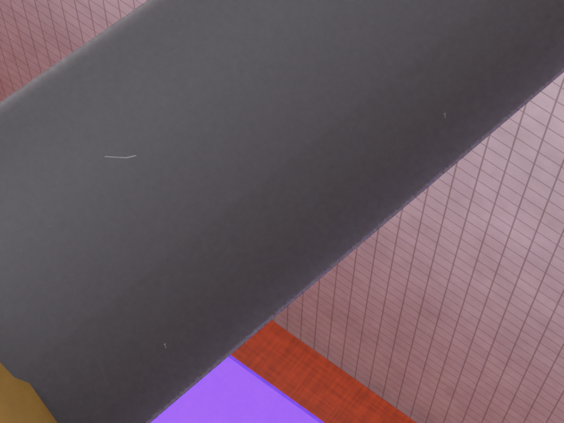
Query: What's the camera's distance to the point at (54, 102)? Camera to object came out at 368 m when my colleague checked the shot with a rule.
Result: About 368 mm, going by the photo. Is 368 m a typo?
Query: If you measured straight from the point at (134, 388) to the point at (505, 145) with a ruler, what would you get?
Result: 779 mm
